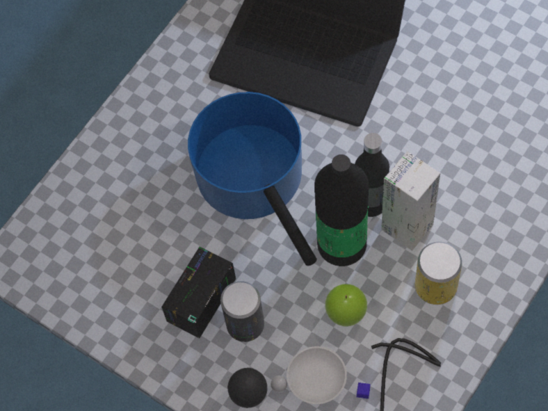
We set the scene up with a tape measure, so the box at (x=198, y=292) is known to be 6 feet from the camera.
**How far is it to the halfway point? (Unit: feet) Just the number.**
3

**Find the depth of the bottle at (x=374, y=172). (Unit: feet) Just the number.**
6

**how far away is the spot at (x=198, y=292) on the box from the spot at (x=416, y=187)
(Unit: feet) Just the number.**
1.1

